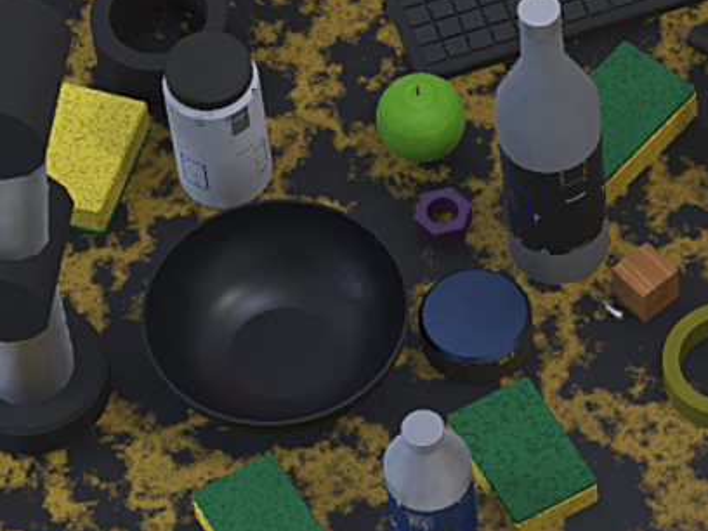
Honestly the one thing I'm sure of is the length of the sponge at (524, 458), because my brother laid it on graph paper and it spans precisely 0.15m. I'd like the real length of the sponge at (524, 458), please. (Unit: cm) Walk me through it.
True span = 15.0 cm (your figure)
There's nothing to calculate: the length is 15.0 cm.
